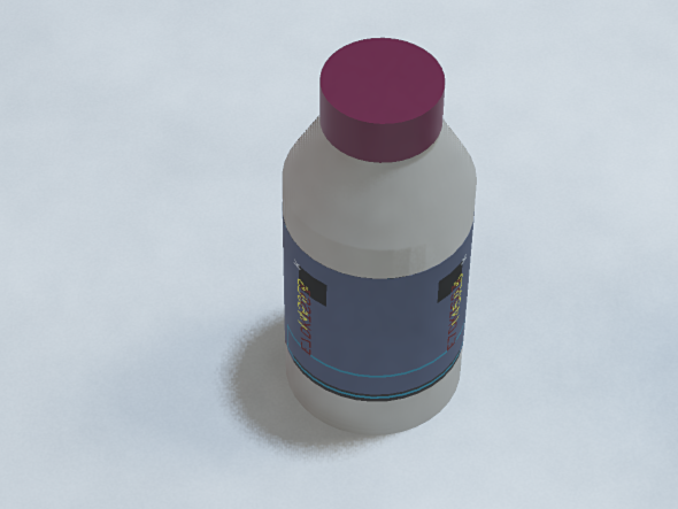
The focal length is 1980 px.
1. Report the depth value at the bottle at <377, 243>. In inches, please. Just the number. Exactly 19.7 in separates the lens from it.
19.7
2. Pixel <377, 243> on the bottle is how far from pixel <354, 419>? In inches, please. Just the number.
2.9
